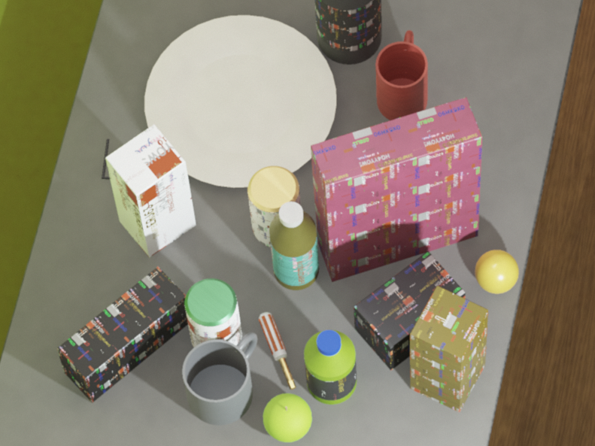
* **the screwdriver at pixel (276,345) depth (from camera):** 389 cm.
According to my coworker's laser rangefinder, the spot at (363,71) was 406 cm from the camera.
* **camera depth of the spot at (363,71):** 406 cm.
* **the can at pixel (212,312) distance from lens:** 379 cm.
